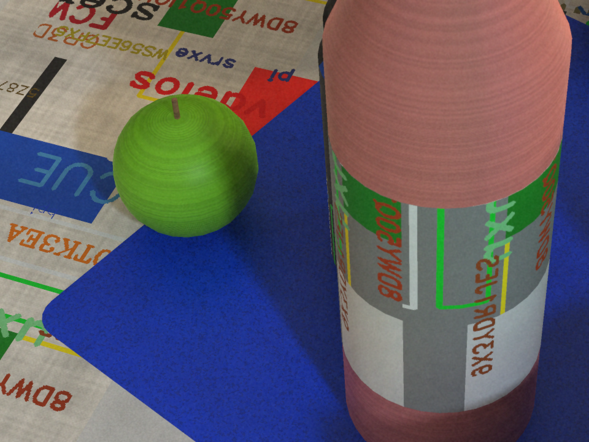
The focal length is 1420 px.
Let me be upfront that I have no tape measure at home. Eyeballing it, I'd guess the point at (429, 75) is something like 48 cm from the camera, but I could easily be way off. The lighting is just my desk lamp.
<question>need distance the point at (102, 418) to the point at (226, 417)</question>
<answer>5 cm</answer>
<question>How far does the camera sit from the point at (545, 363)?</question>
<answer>57.4 cm</answer>
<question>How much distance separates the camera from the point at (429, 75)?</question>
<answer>40.1 cm</answer>
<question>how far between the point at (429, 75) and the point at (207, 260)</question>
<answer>24.3 cm</answer>
